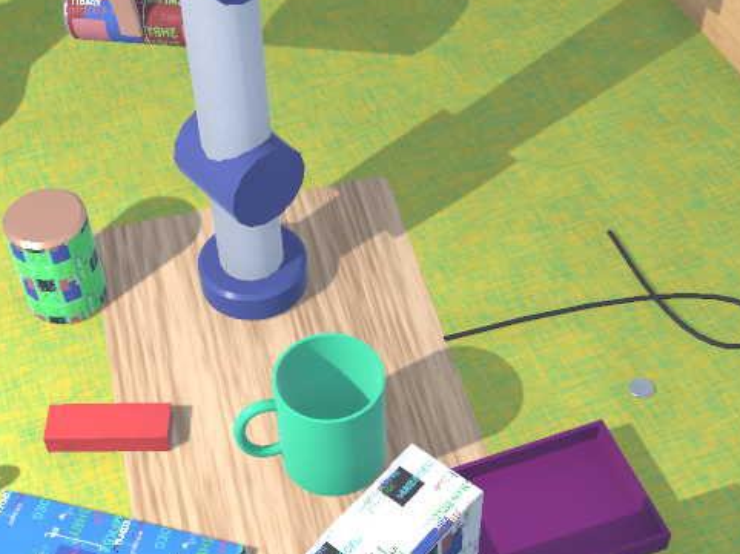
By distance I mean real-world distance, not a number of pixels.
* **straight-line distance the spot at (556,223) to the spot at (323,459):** 37.8 cm.
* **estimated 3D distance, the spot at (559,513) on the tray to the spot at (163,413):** 34 cm.
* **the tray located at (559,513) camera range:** 103.5 cm.
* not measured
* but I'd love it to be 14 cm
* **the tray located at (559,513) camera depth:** 103.5 cm.
